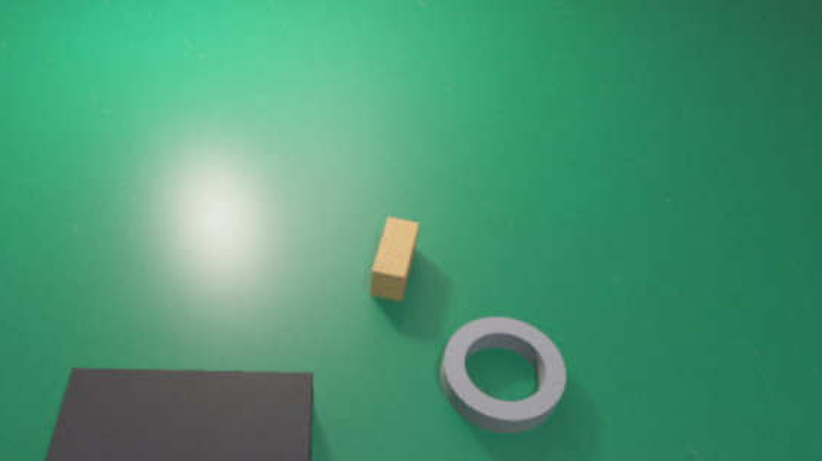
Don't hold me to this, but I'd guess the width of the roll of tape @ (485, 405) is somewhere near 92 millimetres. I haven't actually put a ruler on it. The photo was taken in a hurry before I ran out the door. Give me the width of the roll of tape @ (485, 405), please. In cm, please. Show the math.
Depth ≈ 64.3 cm
Edge pixels: (446, 347), (556, 402)
Apparent span = sqrt((556 - 446)^2 + (402 - 347)^2) = 123 px
Focal length ≈ 710 px
True span = depth * apparent span / focal length = 64.3 * 123 / 710 = 11.1 cm
